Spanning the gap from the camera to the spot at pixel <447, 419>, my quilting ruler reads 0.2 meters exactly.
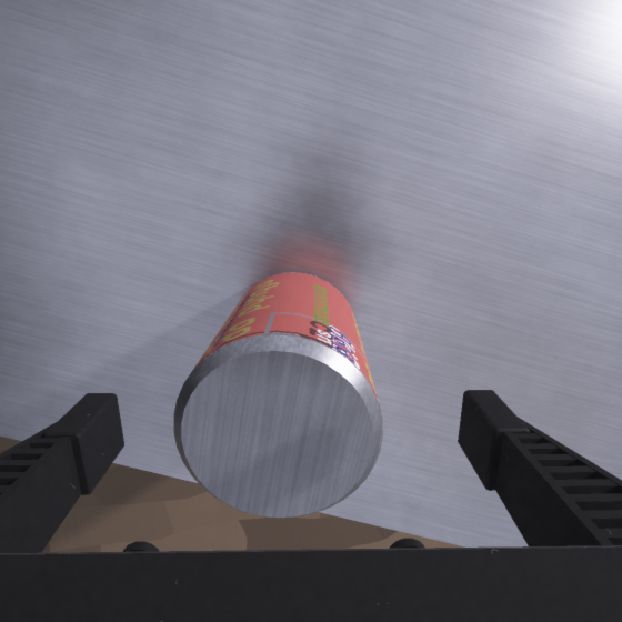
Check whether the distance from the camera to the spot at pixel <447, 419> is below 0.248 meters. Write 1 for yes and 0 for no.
1
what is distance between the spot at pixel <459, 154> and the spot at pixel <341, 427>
0.122 meters
